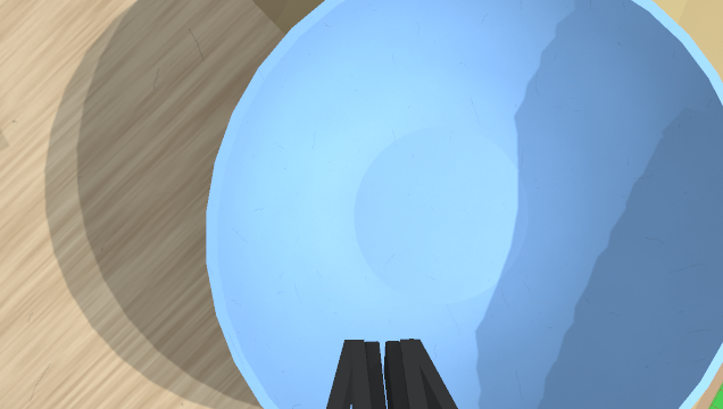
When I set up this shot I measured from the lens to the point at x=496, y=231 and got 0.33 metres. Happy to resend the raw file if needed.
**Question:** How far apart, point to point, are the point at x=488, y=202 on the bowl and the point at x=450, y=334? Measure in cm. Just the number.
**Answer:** 6.6

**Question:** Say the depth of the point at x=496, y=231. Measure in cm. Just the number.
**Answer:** 33

